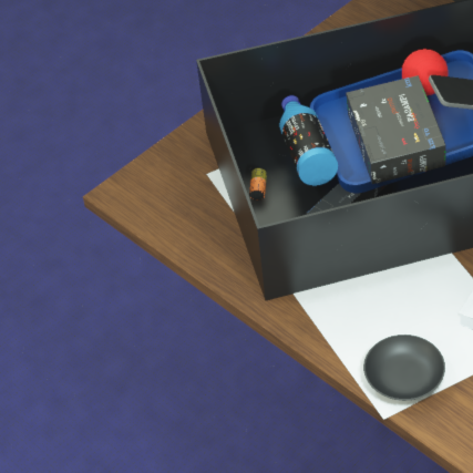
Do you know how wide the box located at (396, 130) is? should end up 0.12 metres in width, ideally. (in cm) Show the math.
Distance from the camera ≈ 234.4 cm
Endpoints: (357, 138), (434, 119)
Span in pixels = √((434 - 357)² + (138 - 119)²) = 79 px
Focal length ≈ 1460 px
Physical span = distance from the camera × span in pixels / focal length = 234.4 × 79 / 1460 = 12.7 cm
